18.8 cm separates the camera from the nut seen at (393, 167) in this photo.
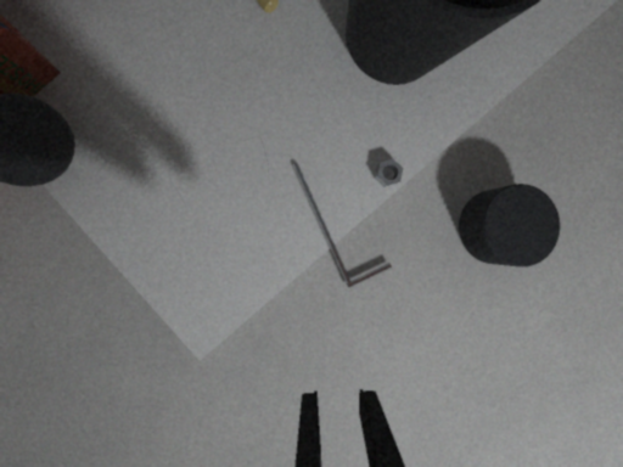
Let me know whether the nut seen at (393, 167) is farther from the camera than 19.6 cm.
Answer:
no
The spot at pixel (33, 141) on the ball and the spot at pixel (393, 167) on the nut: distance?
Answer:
Measured point to point, the spot at pixel (33, 141) on the ball and the spot at pixel (393, 167) on the nut are 15 cm apart.
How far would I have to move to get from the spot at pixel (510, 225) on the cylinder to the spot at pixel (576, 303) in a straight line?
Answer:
The 3D distance between the spot at pixel (510, 225) on the cylinder and the spot at pixel (576, 303) comes to 7 cm.
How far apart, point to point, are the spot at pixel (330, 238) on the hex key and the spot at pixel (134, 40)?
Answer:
Between the spot at pixel (330, 238) on the hex key and the spot at pixel (134, 40), the distance is 12.9 cm.
